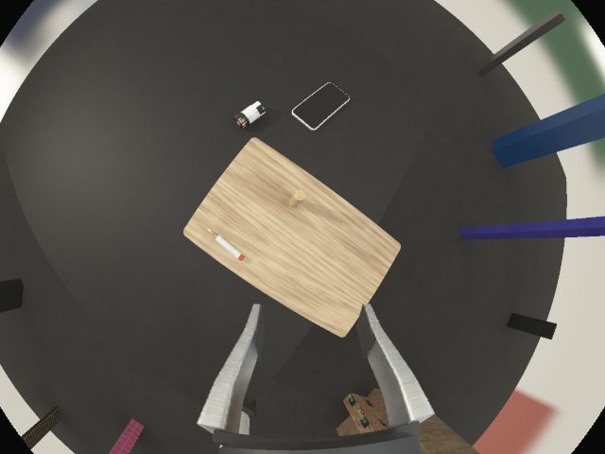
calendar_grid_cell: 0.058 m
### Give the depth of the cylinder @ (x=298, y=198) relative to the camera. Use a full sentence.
The distance between the lens and the cylinder @ (x=298, y=198) is 0.352 m.

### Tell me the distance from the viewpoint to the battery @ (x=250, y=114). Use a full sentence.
Seen from the camera, the battery @ (x=250, y=114) lies at a depth of 0.399 m.

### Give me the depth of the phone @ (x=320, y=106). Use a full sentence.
Along the camera's viewing axis, the phone @ (x=320, y=106) is 0.449 m out.

